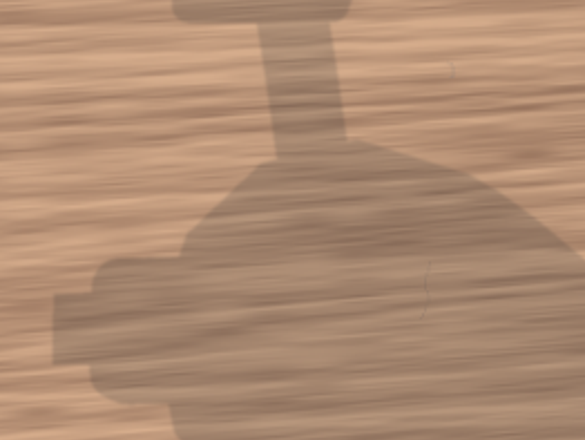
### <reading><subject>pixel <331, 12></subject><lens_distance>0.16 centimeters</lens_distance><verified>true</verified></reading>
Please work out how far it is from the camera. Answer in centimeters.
Roughly 25 centimeters. The 0.16 centimeters figure must have the wrong number or unit.

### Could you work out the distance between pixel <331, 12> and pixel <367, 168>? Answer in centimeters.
3.7 centimeters

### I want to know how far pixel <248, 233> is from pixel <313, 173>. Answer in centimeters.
2 centimeters

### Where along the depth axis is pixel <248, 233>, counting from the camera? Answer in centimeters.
24.3 centimeters

